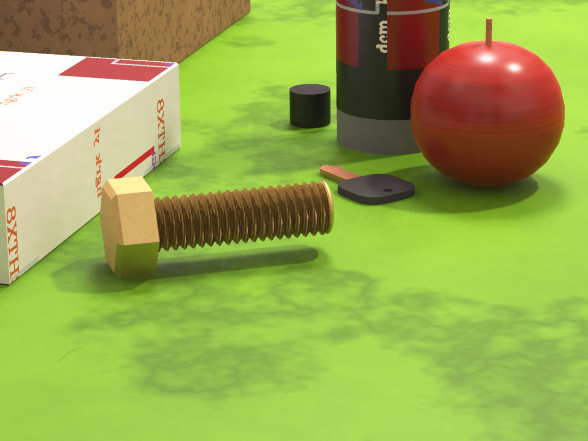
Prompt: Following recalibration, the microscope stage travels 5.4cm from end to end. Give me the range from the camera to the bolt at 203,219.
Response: Around 71.4cm

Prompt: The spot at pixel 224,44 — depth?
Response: Around 103.6cm

